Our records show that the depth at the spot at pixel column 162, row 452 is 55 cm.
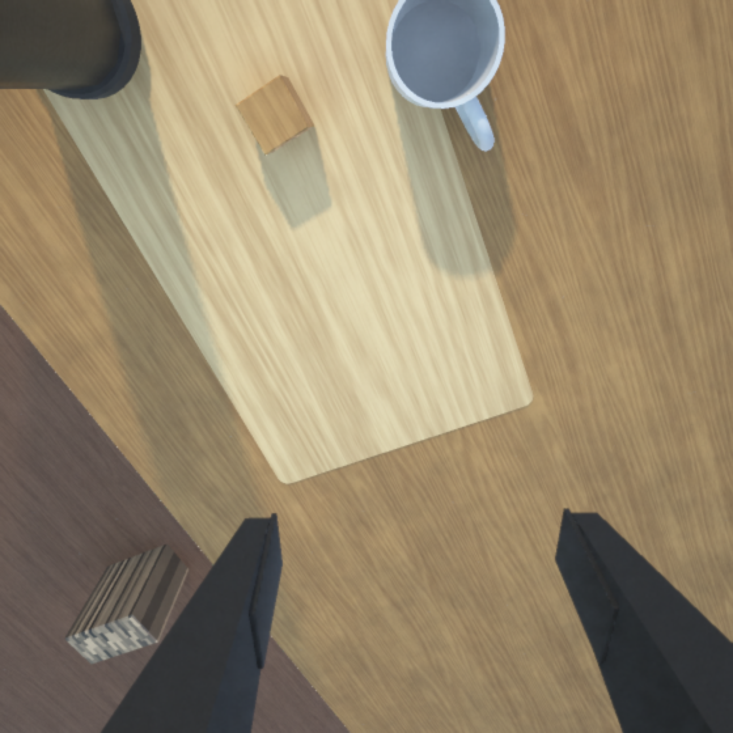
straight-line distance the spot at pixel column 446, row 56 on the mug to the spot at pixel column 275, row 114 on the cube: 13 cm
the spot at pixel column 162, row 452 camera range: 55 cm
